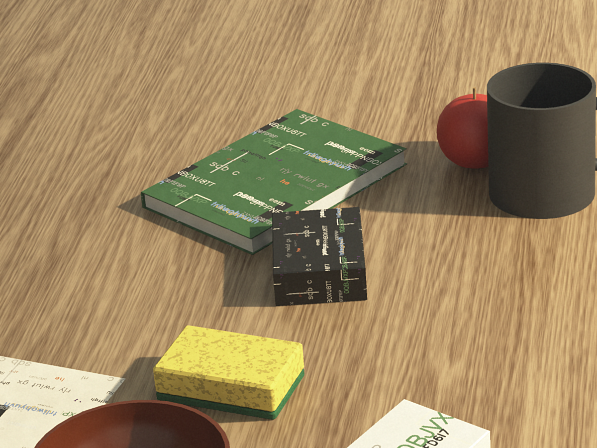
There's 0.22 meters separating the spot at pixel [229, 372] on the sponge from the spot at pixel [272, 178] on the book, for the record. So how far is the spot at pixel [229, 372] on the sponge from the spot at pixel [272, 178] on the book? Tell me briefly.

0.22 meters

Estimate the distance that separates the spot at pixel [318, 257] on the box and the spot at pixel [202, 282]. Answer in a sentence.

It comes to 0.07 meters.

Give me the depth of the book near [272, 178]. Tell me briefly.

Depth: 1.19 meters.

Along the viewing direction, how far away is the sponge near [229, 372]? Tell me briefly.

0.99 meters from the camera.

